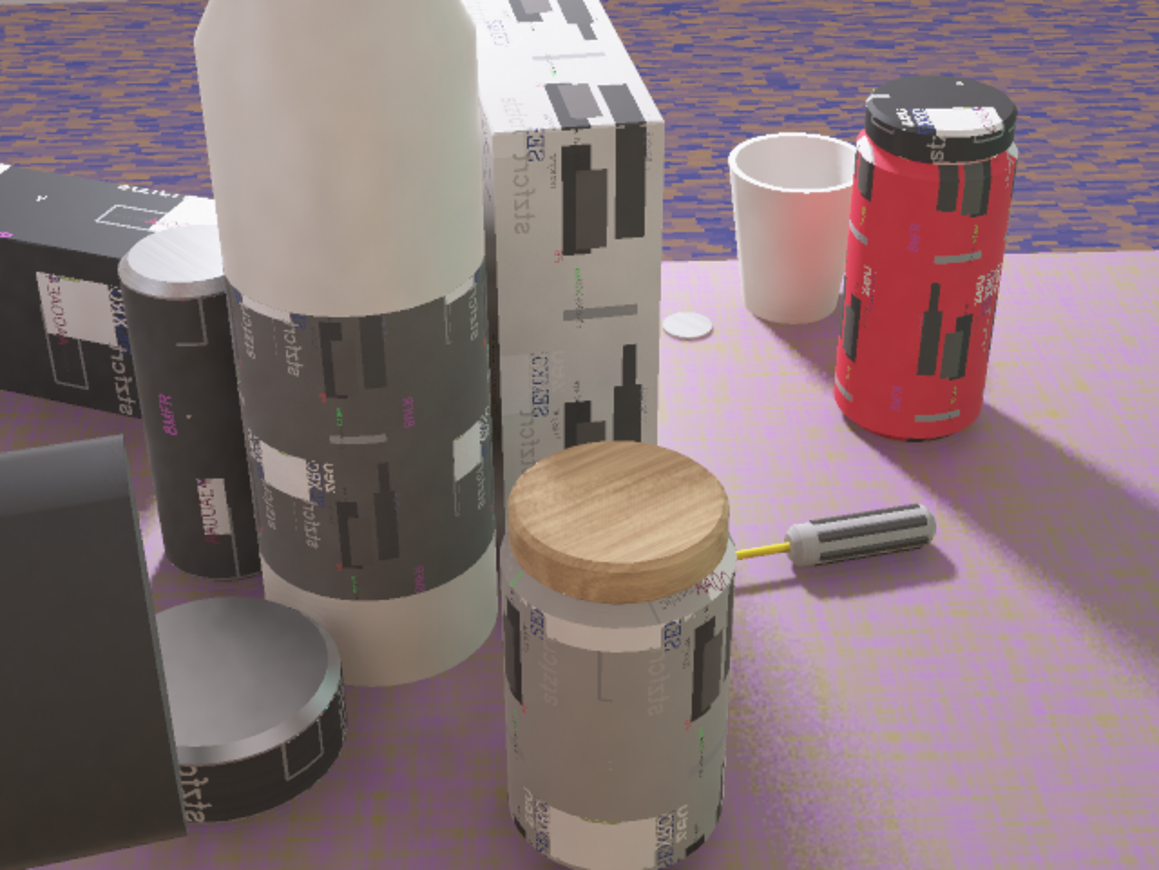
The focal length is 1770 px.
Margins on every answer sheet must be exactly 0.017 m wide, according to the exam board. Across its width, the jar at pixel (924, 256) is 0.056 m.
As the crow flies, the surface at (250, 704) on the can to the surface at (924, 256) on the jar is 0.287 m.
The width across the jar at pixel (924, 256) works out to 0.056 m.
